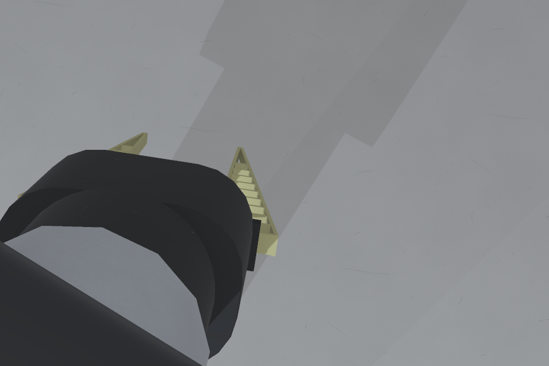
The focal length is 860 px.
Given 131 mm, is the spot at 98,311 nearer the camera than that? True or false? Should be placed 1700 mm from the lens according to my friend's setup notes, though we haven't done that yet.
False
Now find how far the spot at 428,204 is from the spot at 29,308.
496 mm
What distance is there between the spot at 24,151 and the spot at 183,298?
455 mm
